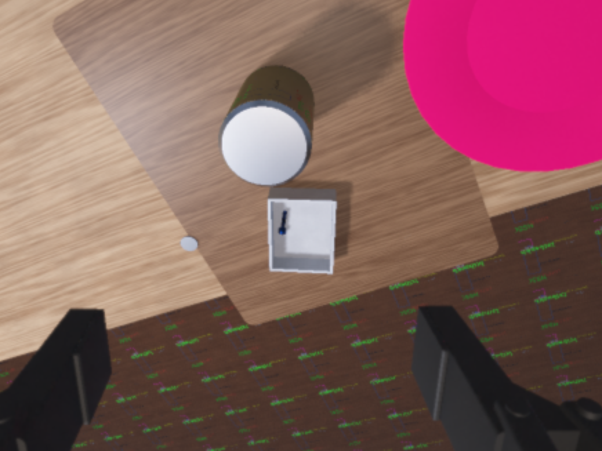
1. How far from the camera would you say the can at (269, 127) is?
The z-distance from the camera to the can at (269, 127) is 14 in.
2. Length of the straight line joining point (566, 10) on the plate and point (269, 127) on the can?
The segment joining point (566, 10) on the plate and point (269, 127) on the can has a length of 10.7 in.
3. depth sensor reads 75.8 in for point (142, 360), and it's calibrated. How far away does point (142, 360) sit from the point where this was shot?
The range from the camera to point (142, 360) is 75.8 in.
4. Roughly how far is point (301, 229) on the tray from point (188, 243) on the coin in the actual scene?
The segment joining point (301, 229) on the tray and point (188, 243) on the coin has a length of 5.3 in.
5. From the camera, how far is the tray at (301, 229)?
Relative to the camera, the tray at (301, 229) sits at a depth of 21 in.
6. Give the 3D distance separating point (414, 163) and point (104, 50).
The Euclidean distance from point (414, 163) to point (104, 50) measures 12.8 in.
